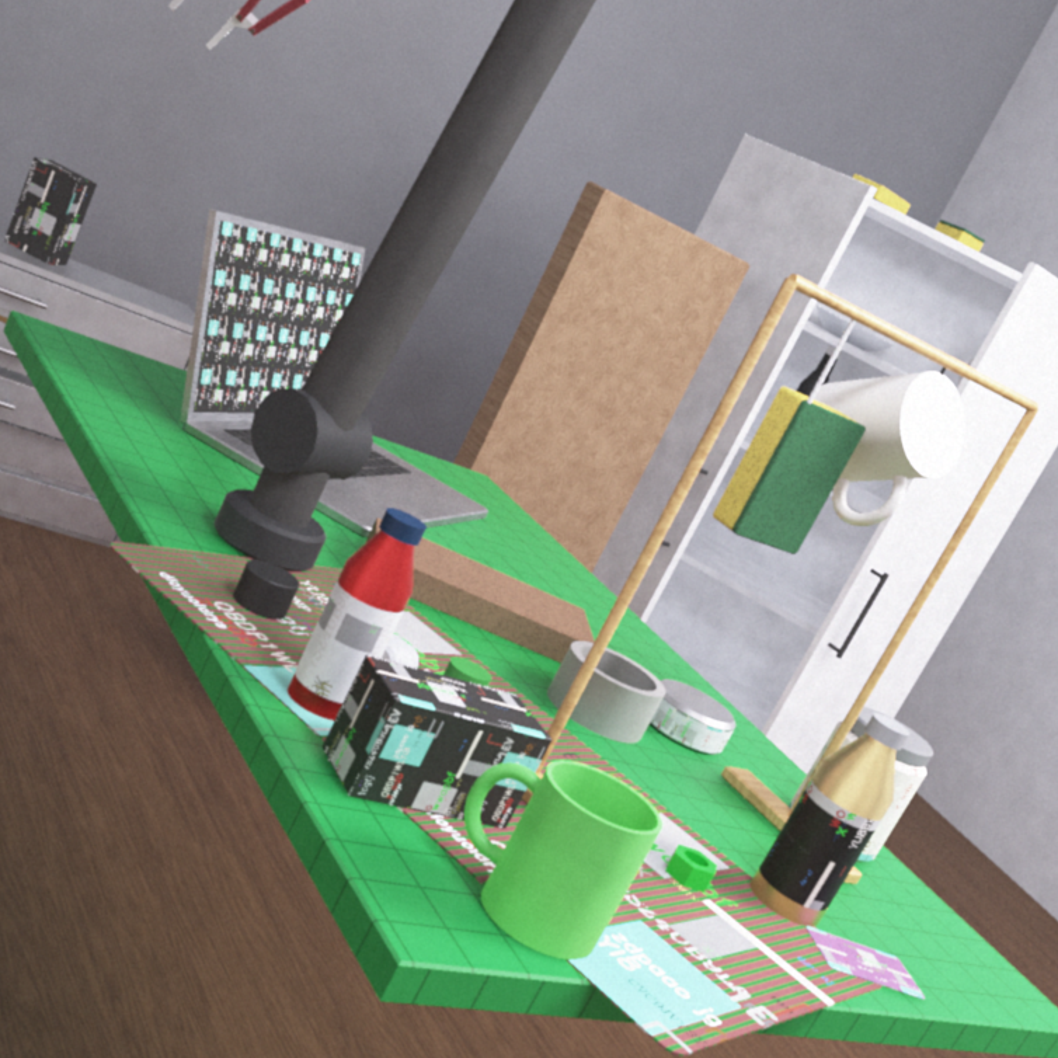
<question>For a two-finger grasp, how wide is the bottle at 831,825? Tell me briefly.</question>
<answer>Probably around 5.8 cm.</answer>
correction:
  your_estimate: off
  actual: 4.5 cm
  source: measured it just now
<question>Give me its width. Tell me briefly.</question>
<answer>4.5 cm wide.</answer>
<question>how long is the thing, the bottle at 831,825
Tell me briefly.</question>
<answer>13 cm.</answer>
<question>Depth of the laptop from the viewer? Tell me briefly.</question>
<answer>Depth: 131.2 cm.</answer>
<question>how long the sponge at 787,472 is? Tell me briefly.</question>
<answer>8.4 cm.</answer>
